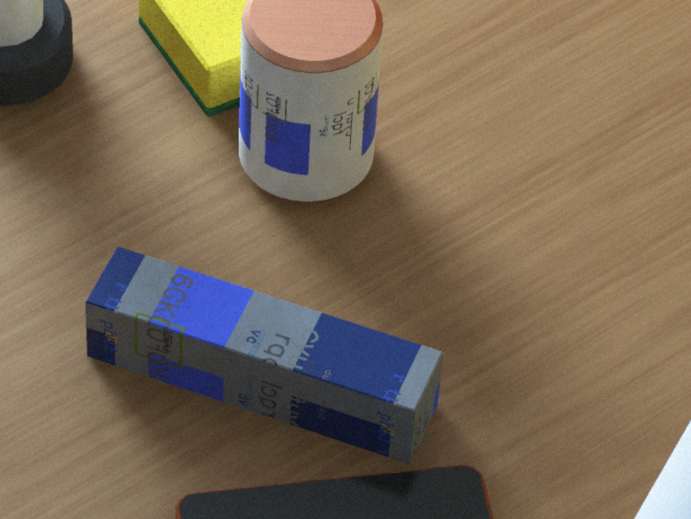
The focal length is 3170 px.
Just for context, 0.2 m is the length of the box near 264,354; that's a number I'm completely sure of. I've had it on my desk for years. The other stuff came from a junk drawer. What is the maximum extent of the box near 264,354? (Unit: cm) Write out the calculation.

True size ≈ 20.0 cm (given)
Answer: 20.0 cm
